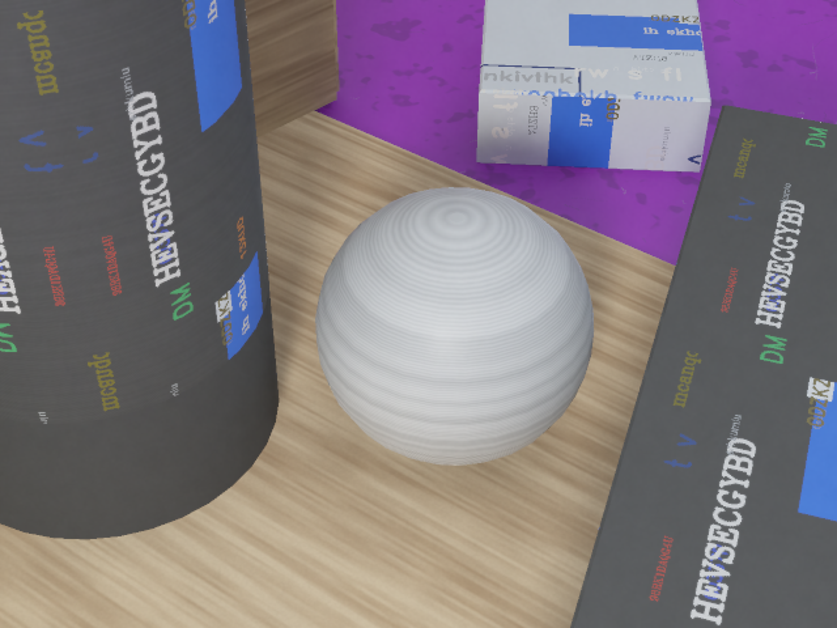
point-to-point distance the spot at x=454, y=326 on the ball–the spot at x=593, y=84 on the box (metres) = 0.151
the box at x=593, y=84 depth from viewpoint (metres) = 0.445
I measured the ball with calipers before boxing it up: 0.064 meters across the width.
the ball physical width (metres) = 0.064
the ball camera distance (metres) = 0.318
